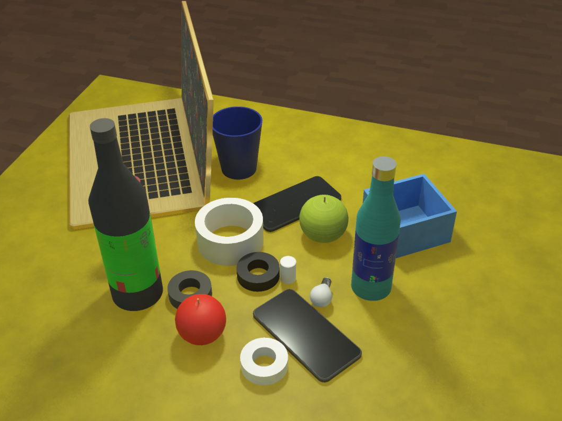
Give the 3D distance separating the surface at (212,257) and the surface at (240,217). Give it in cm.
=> 9.1 cm.
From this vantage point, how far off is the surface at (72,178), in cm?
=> 125.5 cm.
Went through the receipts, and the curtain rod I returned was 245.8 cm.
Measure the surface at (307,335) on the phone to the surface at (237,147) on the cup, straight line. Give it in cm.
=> 36.6 cm.
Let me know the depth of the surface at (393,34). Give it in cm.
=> 326.2 cm.
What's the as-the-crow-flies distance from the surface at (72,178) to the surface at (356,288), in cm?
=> 54.4 cm.
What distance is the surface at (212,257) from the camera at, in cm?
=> 110.6 cm.
